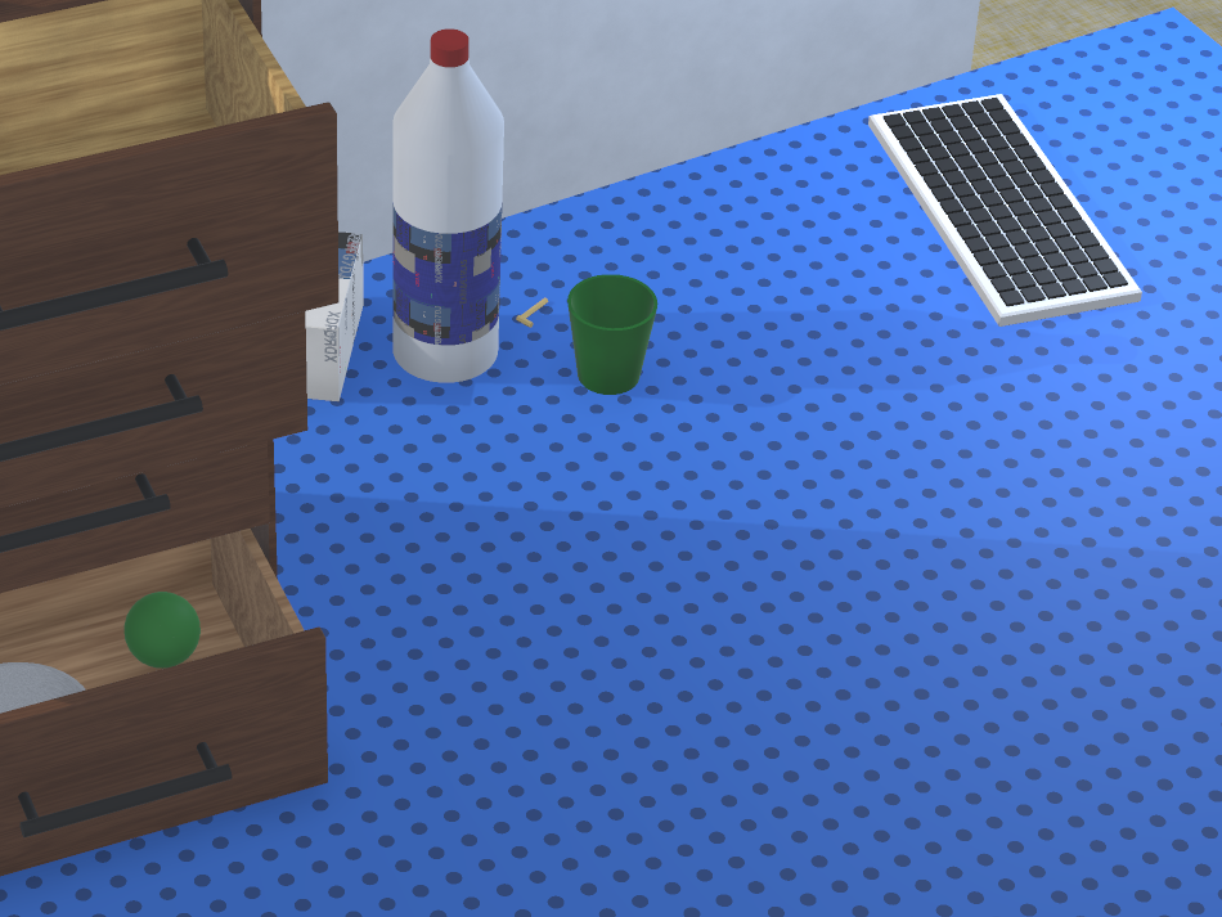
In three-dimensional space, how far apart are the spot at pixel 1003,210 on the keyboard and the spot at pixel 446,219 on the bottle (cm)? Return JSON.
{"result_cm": 56}
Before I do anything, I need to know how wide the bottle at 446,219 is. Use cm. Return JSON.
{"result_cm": 9}
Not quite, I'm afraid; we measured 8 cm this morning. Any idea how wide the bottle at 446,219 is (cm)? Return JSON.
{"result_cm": 8}
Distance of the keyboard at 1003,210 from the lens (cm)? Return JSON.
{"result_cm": 276}
